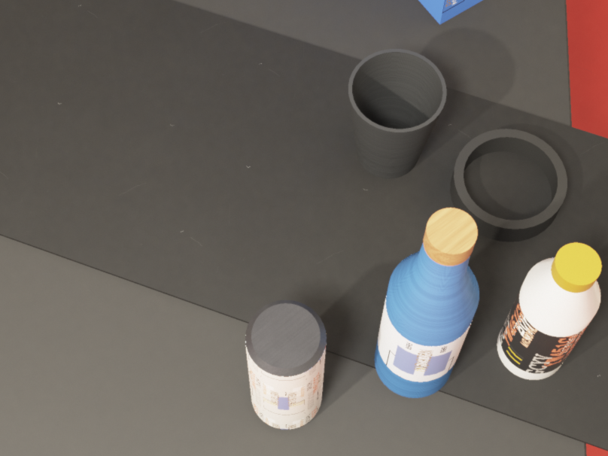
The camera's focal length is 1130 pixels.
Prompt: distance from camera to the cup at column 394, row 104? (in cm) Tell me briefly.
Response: Roughly 92.9 centimetres.

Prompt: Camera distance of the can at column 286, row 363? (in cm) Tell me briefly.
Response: Roughly 72.7 centimetres.

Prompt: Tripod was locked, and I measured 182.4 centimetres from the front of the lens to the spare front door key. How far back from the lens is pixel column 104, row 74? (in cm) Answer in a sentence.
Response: I'd estimate 97.6 centimetres.

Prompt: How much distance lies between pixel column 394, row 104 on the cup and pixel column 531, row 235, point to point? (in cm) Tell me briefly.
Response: Roughly 15.4 centimetres.

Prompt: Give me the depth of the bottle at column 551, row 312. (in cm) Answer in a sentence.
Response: The bottle at column 551, row 312 sits about 75.5 centimetres away.

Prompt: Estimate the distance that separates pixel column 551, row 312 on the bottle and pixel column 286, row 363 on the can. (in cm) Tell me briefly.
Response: approx 18.1 centimetres

